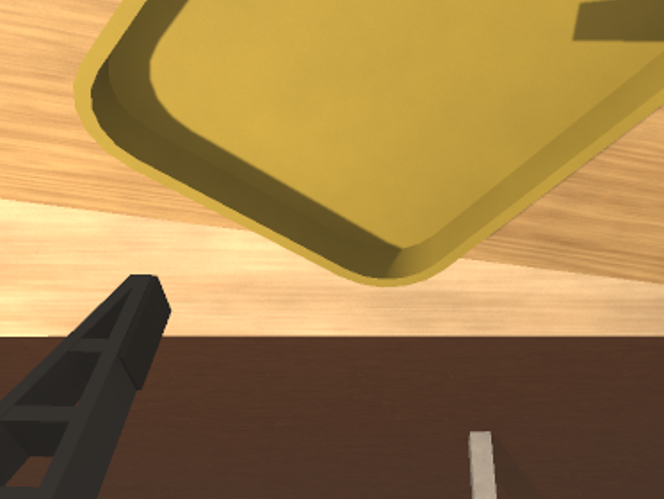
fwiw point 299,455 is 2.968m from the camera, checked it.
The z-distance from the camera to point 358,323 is 0.404m.
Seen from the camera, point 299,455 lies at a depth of 2.968m.
